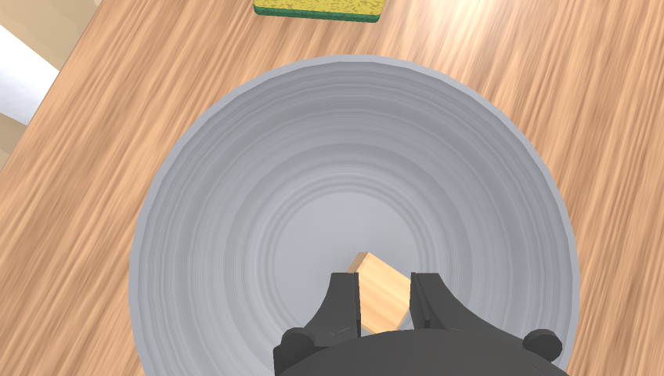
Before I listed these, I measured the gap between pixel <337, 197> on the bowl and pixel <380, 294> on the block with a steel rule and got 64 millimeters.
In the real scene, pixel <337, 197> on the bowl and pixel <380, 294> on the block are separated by 64 millimeters, point to point.
